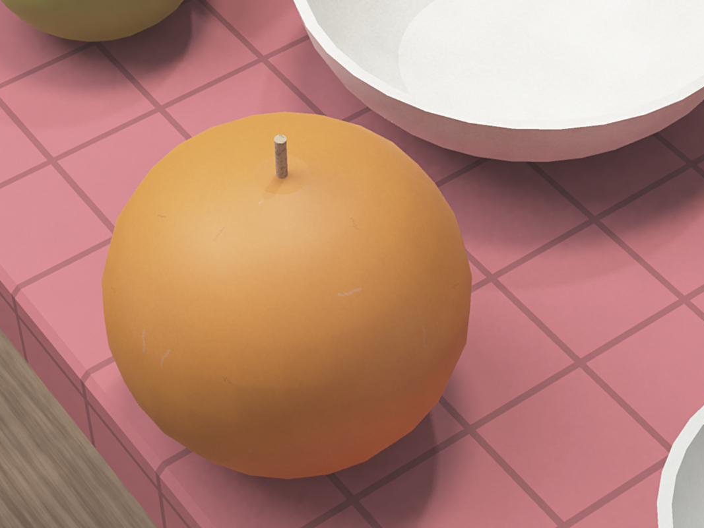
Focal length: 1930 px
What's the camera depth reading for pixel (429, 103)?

about 46.7 centimetres

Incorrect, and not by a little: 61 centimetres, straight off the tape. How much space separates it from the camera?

61 centimetres

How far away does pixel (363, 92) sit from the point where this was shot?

about 62.5 centimetres

